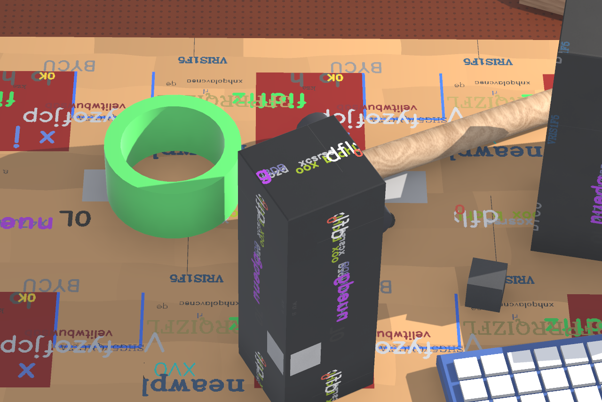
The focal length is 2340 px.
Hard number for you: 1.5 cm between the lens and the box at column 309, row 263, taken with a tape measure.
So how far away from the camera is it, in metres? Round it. About 1.5 meters, going by the photo. Is 1.5 cm a typo?
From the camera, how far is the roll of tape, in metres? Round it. Close to 1.8 meters.
